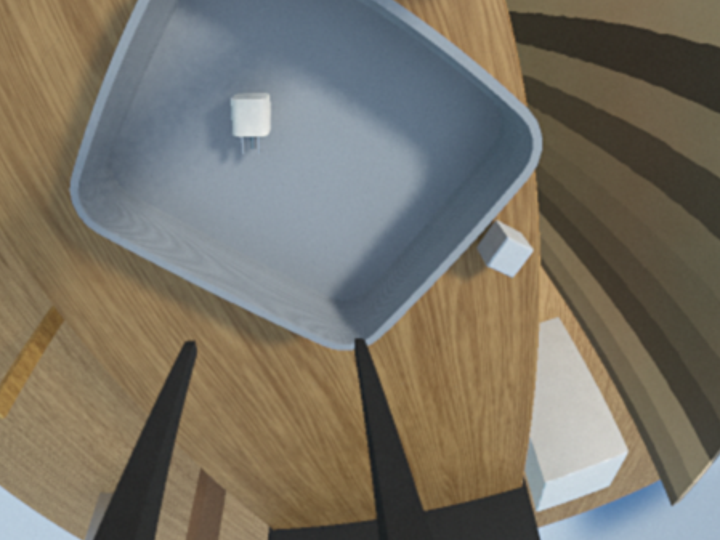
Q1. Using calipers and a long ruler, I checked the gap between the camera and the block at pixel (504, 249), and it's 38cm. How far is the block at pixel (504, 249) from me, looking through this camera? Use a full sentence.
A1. The camera is separated from the block at pixel (504, 249) by 38cm.

